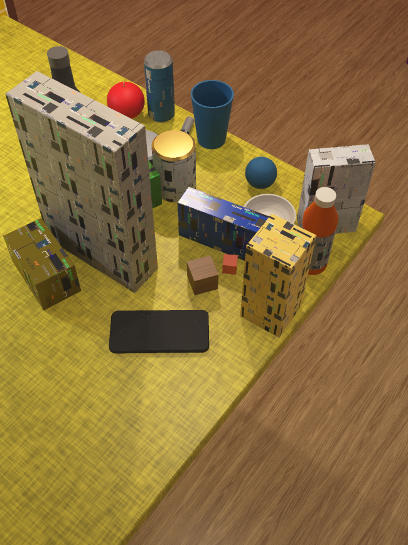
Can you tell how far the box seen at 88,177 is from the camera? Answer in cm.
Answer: 89.5 cm.
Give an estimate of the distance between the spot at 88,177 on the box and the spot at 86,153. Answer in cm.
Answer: 4.8 cm.
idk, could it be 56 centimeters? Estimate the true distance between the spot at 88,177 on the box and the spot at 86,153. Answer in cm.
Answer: 4.8 cm.
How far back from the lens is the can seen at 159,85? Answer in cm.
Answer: 122.2 cm.
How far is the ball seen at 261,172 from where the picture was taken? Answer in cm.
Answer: 115.1 cm.
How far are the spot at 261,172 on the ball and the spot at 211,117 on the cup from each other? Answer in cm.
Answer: 13.7 cm.
